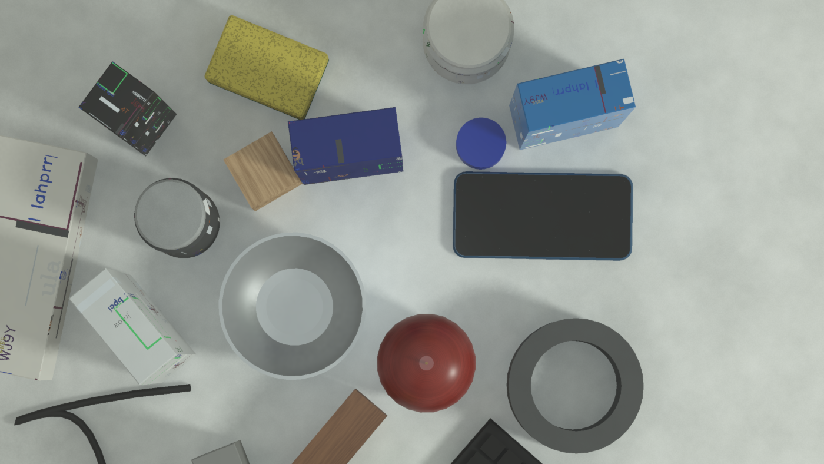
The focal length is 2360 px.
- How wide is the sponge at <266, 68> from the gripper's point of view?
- 0.06m
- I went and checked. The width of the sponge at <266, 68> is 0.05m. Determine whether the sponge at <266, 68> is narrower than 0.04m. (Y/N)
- N
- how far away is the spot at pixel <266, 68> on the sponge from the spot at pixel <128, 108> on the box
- 0.15m
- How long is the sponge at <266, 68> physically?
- 0.08m
